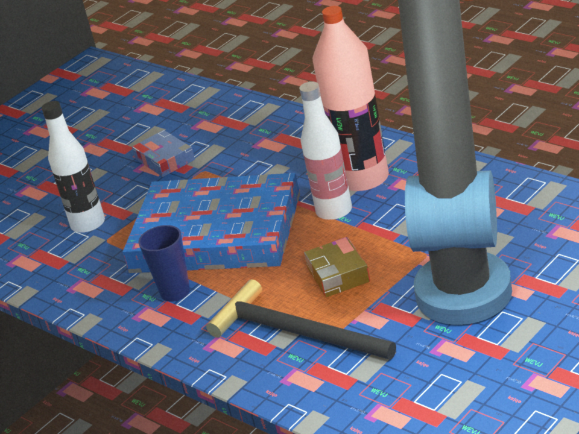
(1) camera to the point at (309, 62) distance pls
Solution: 423 cm.
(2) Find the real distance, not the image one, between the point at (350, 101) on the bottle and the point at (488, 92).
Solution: 163 cm.
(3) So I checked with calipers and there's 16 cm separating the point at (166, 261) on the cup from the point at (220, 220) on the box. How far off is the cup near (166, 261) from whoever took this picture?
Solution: 218 cm.
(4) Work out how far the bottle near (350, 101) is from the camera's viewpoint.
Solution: 229 cm.
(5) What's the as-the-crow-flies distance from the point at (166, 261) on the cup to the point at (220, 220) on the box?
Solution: 16 cm.
